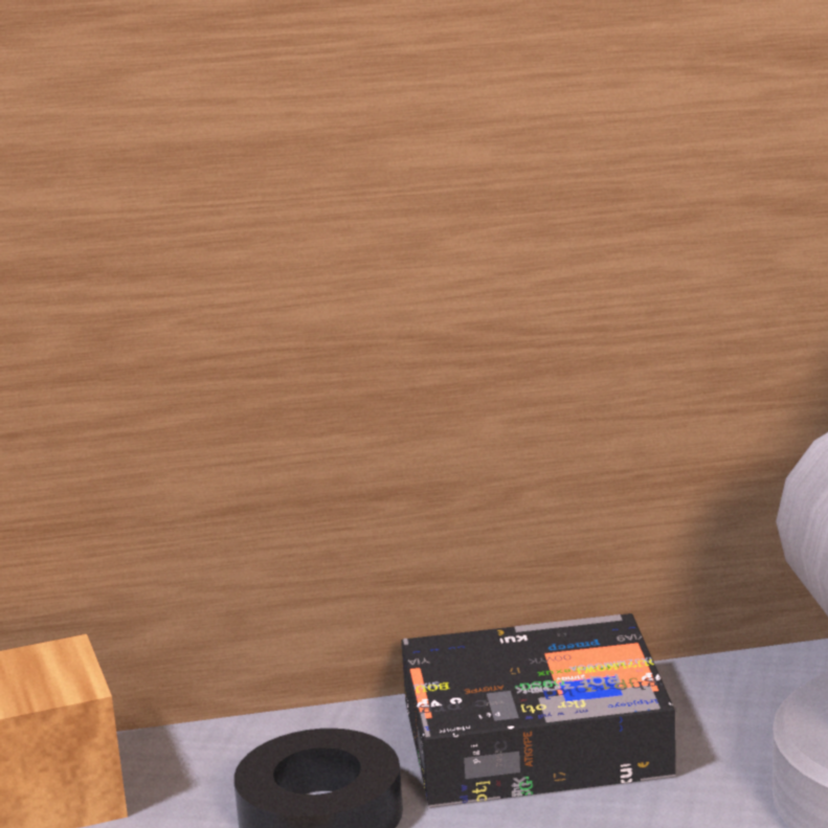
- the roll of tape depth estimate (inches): 30.7
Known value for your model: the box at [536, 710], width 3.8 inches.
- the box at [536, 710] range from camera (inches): 32.3
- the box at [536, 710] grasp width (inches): 3.8
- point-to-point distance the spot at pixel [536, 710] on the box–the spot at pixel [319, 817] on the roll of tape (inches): 3.6
